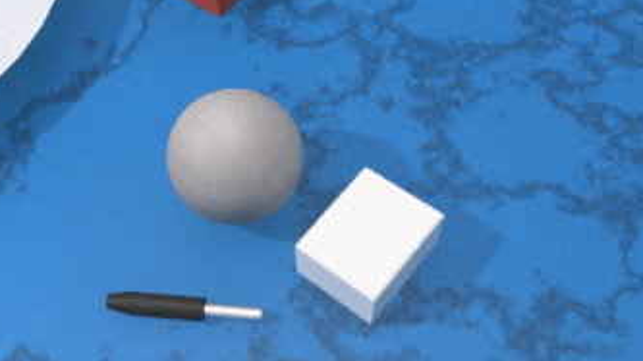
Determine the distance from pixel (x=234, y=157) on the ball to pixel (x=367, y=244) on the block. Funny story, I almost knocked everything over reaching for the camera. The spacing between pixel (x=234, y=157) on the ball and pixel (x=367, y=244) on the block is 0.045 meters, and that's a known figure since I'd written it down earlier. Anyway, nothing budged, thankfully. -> 0.045 meters
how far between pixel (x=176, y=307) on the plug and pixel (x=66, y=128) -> 0.088 meters
